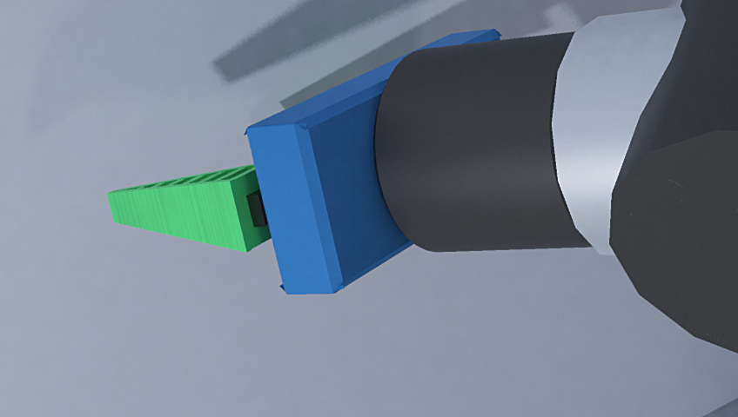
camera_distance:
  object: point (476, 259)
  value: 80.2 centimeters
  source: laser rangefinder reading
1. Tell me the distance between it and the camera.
80.2 centimeters
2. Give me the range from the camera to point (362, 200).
57.1 centimeters
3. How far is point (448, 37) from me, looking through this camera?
65.1 centimeters
